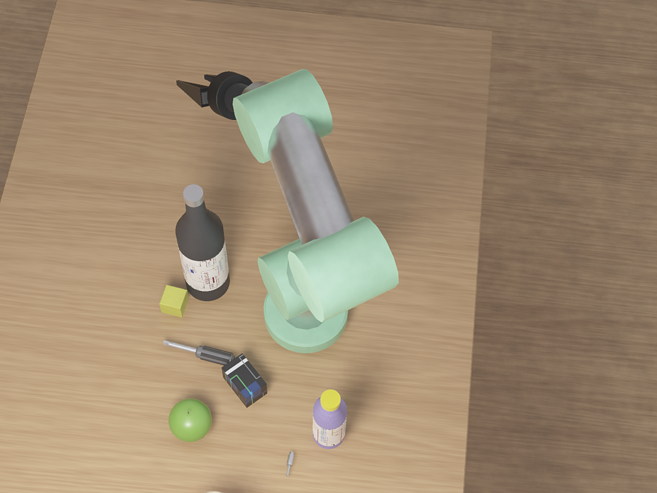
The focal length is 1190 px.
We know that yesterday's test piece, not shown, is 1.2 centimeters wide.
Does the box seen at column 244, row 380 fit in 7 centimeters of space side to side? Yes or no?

Yes.

